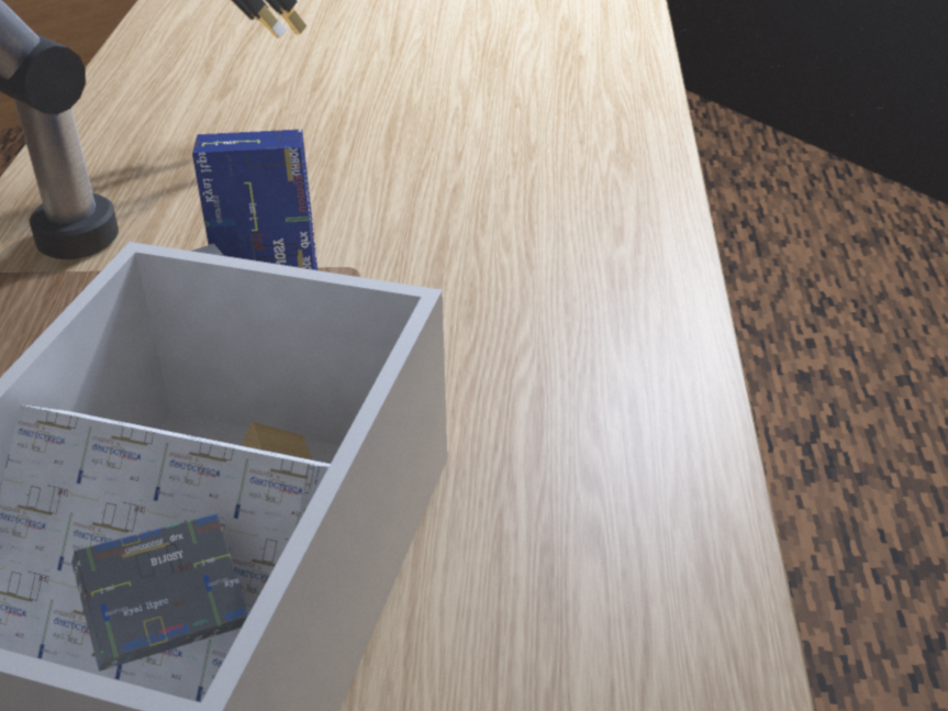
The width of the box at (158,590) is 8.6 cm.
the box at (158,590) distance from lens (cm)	64.6
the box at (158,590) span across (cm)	8.6
